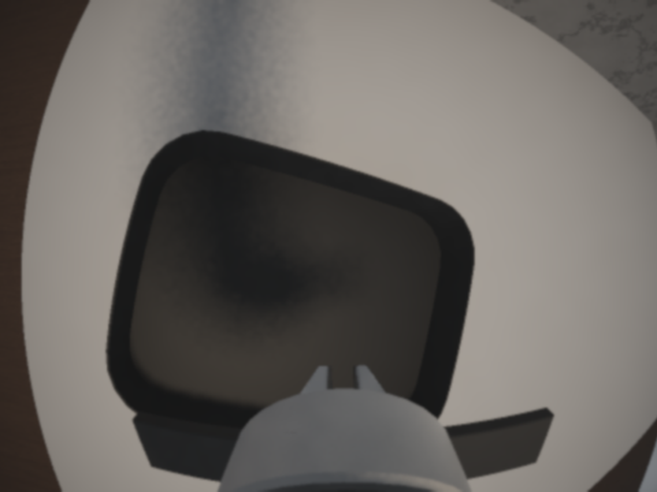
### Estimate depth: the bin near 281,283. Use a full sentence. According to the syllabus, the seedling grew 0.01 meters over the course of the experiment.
Seen from the camera, the bin near 281,283 lies at a depth of 0.289 meters.

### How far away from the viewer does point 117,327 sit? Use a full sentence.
Point 117,327 is at a depth of 0.209 meters.

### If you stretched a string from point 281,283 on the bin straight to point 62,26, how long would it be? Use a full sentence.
The straight-line distance between point 281,283 on the bin and point 62,26 is 1.401 meters.

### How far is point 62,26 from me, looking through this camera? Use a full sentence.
Along the camera's viewing axis, point 62,26 is 0.734 meters out.

